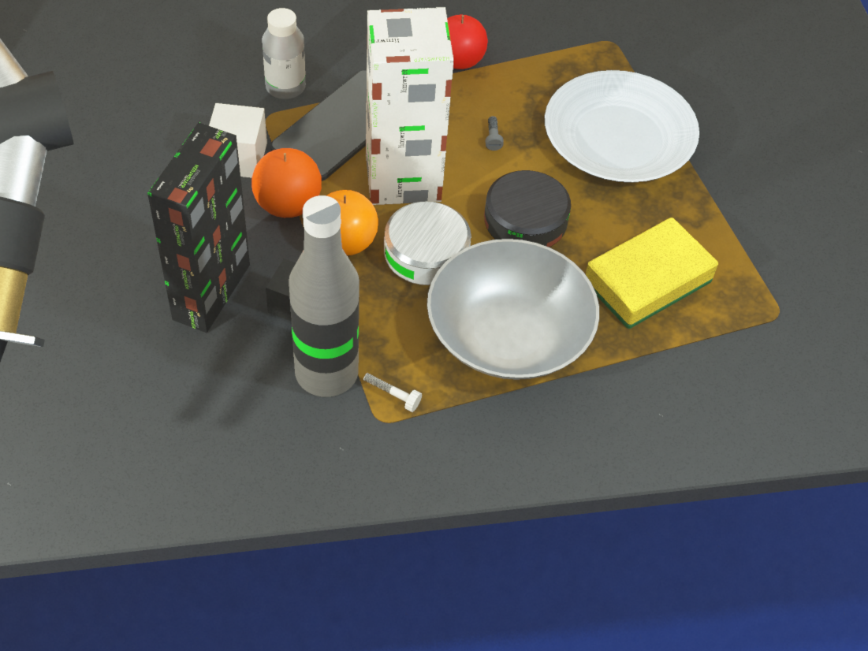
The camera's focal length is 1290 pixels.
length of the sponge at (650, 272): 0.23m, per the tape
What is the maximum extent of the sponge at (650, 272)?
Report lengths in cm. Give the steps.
Physical size ≈ 23.0 cm (given)
So the length is 23.0 cm.
